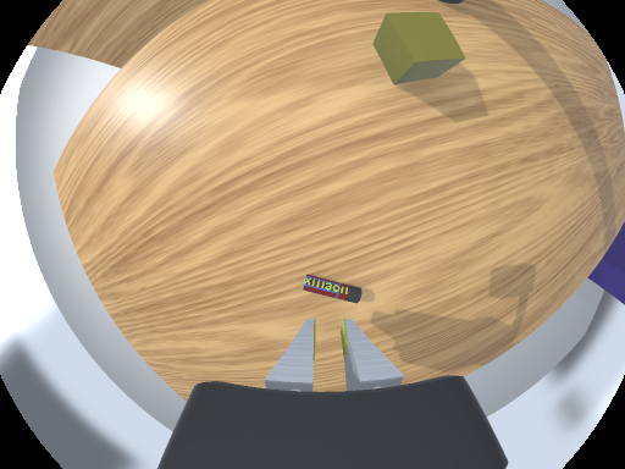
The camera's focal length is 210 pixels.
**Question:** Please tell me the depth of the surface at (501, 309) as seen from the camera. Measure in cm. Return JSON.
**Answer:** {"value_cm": 19.3}

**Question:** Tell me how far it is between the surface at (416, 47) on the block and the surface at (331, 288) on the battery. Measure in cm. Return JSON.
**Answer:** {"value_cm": 19}

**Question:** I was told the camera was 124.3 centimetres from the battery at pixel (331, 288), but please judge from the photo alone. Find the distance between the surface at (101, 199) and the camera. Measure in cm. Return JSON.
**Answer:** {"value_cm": 16.9}

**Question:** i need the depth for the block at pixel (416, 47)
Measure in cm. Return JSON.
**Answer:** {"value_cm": 8.4}

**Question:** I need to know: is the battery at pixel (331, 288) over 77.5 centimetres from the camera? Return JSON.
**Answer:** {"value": false}

